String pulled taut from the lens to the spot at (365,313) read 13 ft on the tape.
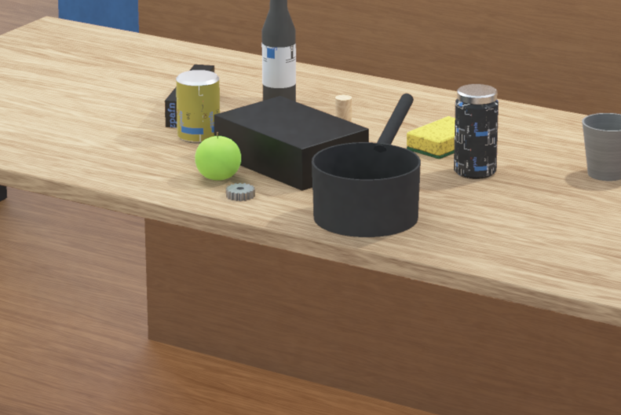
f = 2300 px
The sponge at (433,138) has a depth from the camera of 10.3 ft.
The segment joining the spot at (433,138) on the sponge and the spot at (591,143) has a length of 0.7 ft.
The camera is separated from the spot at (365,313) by 13 ft.
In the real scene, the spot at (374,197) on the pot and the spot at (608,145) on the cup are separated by 1.2 ft, point to point.
